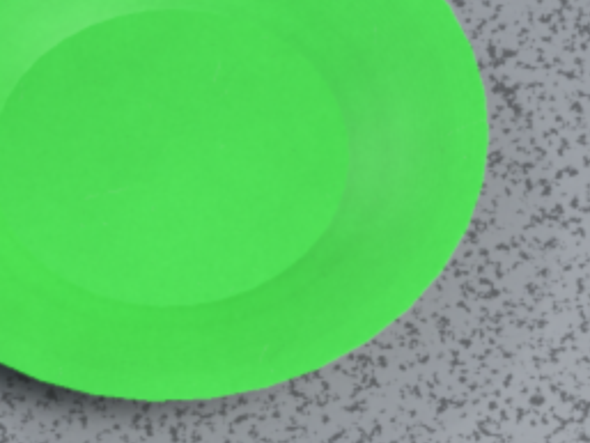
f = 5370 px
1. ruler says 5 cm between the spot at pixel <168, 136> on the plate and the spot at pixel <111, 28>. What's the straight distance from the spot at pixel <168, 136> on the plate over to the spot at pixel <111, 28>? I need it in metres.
It's 0.05 m.
